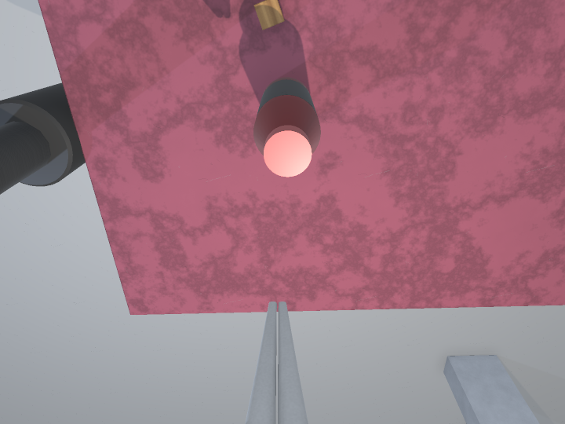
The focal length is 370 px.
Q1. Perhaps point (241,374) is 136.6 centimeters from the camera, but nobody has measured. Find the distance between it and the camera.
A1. Roughly 163.1 centimeters.

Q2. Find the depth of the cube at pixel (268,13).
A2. It's roughly 31.4 centimeters from the lens.

